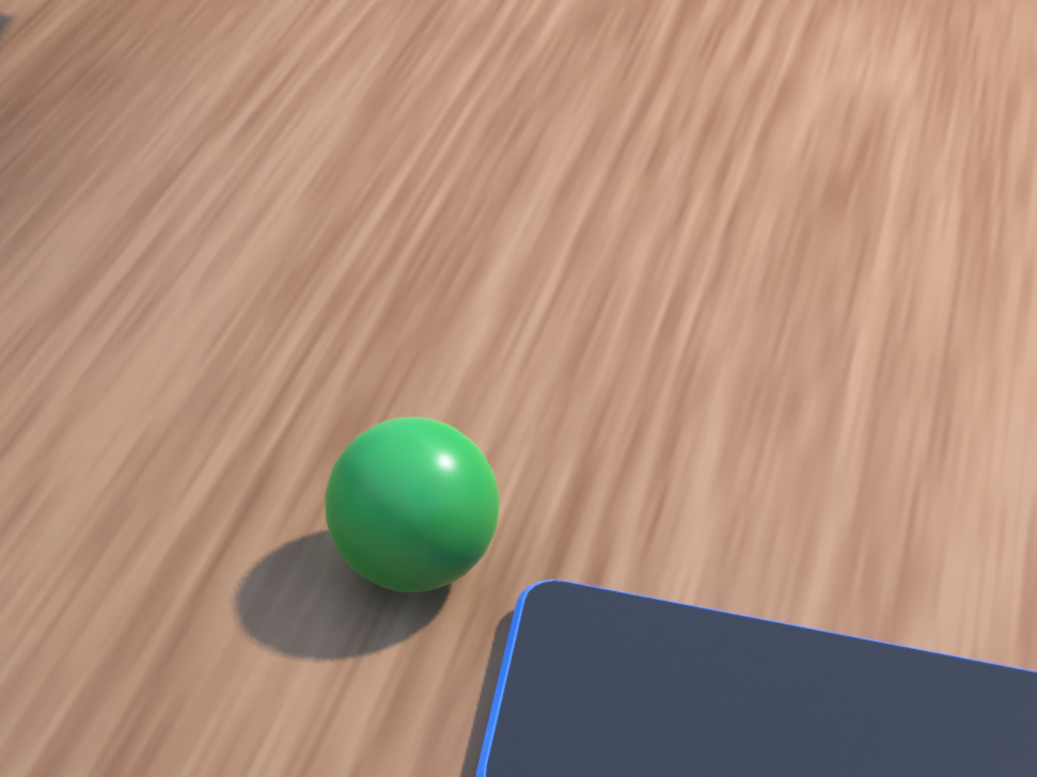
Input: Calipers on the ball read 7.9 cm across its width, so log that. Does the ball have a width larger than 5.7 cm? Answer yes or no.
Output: Yes.
